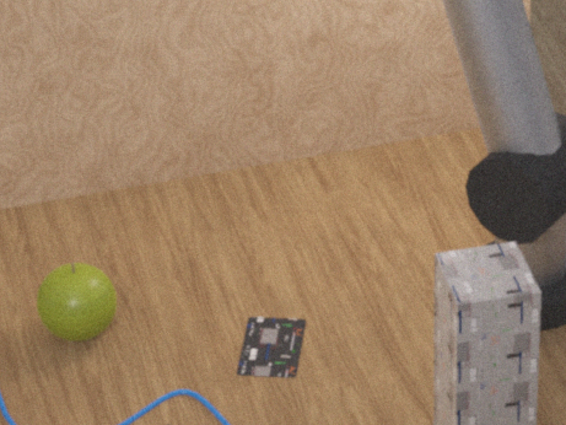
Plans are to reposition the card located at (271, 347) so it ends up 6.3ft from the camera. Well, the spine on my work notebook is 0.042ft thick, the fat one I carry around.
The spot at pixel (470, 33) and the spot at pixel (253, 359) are 1.2ft apart.
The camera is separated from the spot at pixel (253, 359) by 7.1ft.
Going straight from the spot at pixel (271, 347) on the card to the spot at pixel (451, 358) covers 0.9ft.
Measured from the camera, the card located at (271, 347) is 7.1ft away.
